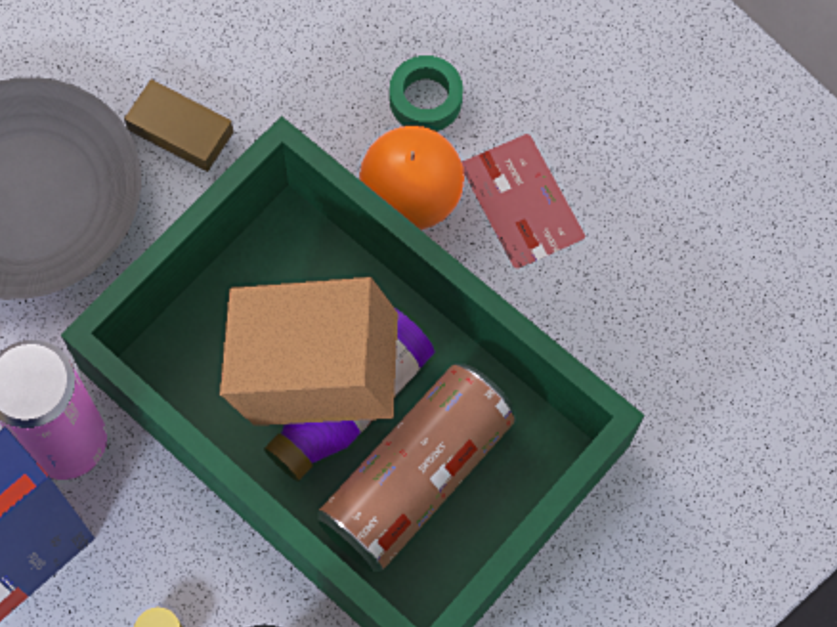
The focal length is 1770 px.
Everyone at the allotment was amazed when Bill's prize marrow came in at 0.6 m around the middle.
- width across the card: 0.05 m
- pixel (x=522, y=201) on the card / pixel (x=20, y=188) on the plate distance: 0.34 m
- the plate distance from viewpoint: 1.21 m
